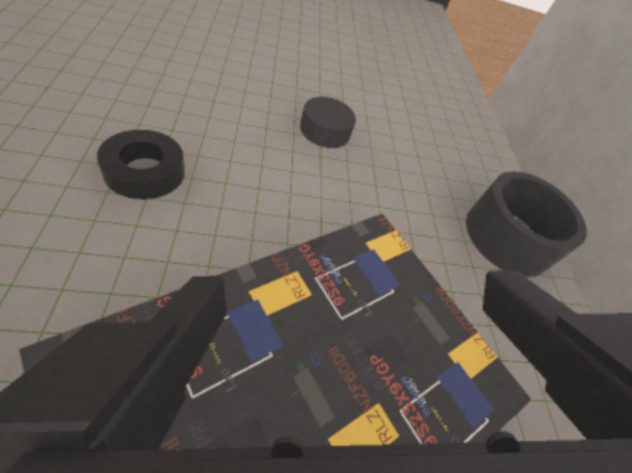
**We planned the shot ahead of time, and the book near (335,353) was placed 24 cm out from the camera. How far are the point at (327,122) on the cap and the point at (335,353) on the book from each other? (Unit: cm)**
It comes to 25.8 cm.

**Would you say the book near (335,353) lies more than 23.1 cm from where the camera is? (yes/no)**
Yes.

